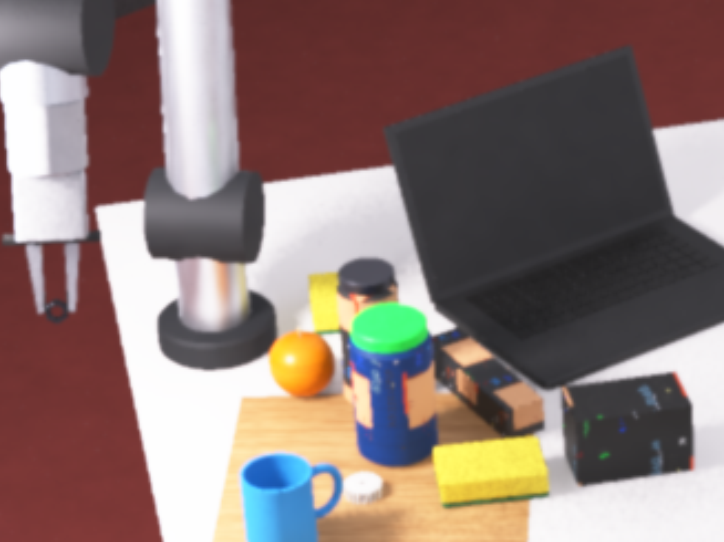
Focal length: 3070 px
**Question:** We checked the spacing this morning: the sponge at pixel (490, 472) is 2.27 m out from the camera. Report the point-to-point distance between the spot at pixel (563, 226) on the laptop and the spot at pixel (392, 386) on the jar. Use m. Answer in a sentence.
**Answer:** The direct distance between the spot at pixel (563, 226) on the laptop and the spot at pixel (392, 386) on the jar works out to 0.35 m.

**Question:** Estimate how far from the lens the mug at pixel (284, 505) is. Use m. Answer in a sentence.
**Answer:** Relative to the camera, the mug at pixel (284, 505) sits at a depth of 2.2 m.

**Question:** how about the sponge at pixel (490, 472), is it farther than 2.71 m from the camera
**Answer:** No

